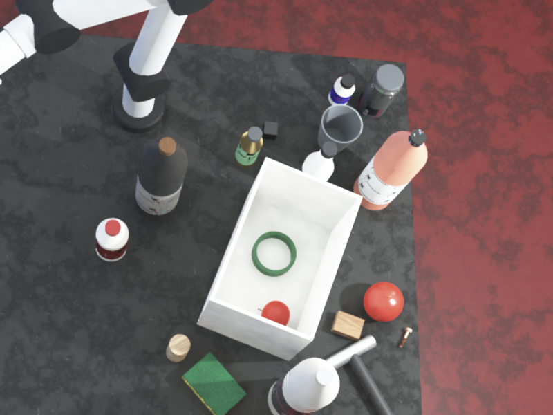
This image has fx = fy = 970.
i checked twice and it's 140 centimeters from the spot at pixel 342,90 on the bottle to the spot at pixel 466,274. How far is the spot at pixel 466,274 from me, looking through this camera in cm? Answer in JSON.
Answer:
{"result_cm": 393}
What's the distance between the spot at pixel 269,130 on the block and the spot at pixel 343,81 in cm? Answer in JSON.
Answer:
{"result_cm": 26}
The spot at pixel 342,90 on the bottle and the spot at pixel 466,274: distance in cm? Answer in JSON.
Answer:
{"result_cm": 140}
